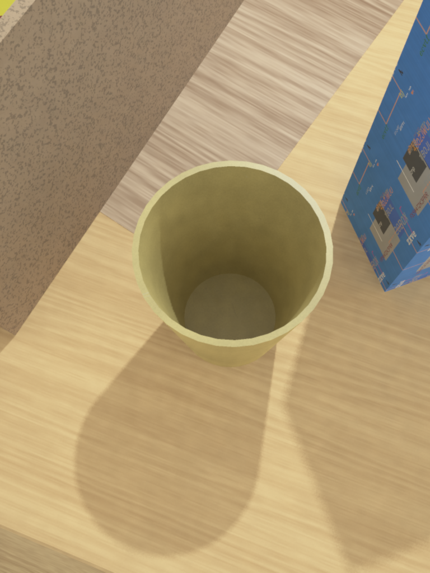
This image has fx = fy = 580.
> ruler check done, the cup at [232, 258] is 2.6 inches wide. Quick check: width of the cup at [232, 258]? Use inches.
2.6 inches
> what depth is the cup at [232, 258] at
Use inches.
10.3 inches
